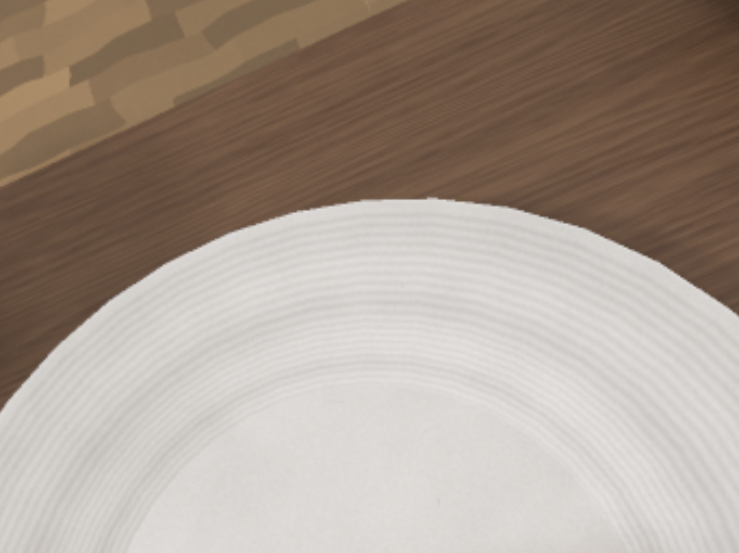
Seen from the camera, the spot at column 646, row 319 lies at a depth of 6.8 inches.
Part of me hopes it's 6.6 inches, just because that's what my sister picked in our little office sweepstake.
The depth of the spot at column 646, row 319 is 6.8 inches.
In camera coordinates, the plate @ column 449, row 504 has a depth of 6.8 inches.
